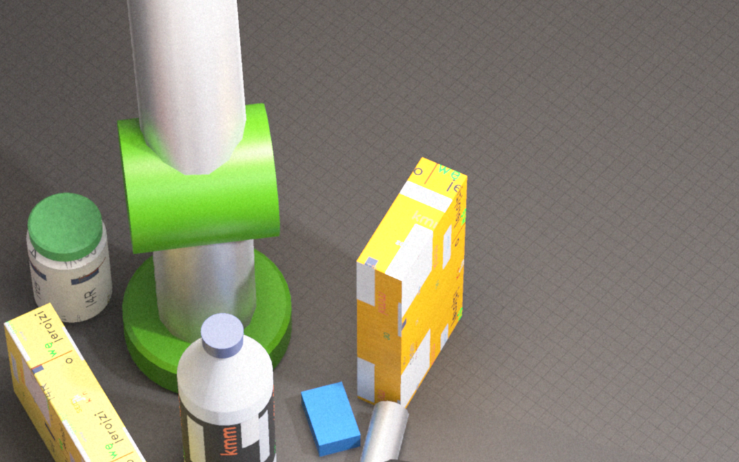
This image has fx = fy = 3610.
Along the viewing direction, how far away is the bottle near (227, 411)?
258 cm from the camera.

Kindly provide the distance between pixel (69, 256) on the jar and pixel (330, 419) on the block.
23 cm

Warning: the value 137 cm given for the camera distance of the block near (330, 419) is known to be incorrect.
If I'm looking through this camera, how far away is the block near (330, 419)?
Its depth is about 271 cm.

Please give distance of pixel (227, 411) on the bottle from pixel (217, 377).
Estimated: 3 cm.

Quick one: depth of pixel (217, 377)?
Around 257 cm.

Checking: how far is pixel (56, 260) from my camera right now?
Looks like 271 cm.

